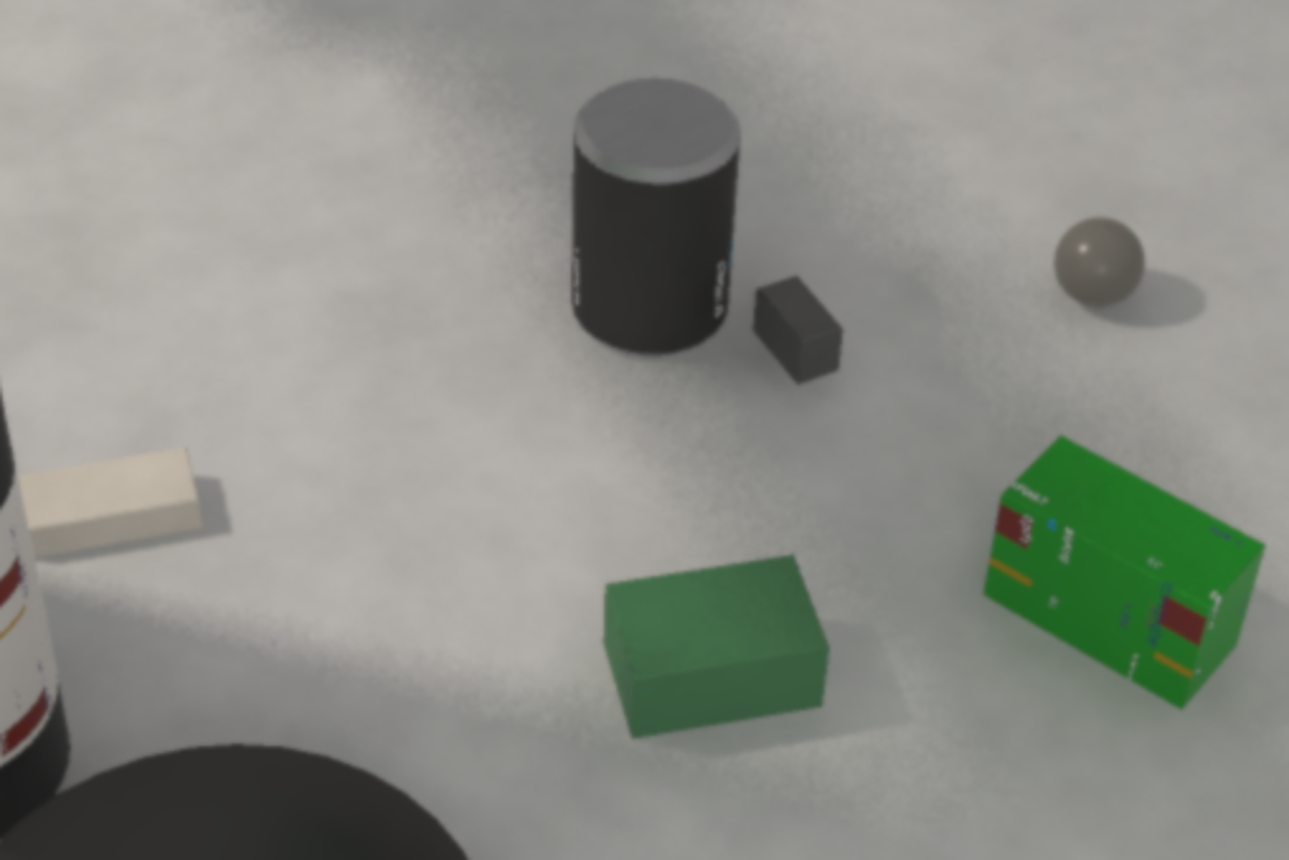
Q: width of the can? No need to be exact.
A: 7 centimeters.
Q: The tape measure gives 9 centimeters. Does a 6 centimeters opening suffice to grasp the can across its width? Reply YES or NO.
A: NO.
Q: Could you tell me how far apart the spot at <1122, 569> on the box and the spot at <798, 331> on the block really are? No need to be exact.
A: 26 centimeters.
